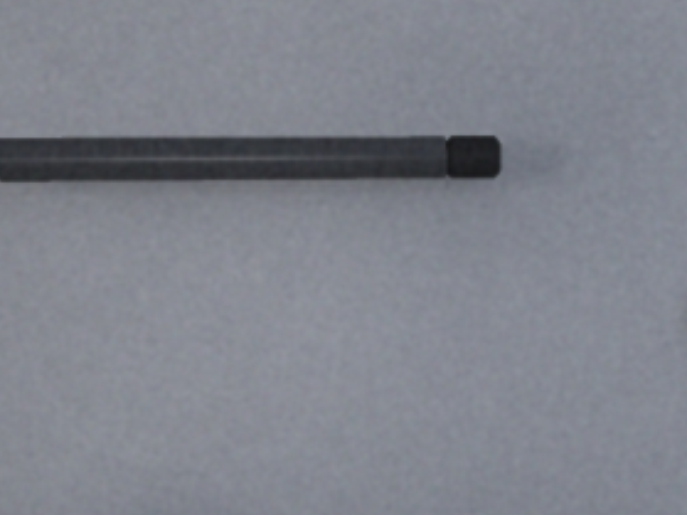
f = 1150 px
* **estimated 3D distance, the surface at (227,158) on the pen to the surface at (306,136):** 1.4 cm
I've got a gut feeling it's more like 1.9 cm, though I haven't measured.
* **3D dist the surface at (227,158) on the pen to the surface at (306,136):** 1.4 cm
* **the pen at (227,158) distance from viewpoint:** 19.9 cm
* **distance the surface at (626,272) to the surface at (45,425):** 10.1 cm
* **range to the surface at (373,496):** 19 cm
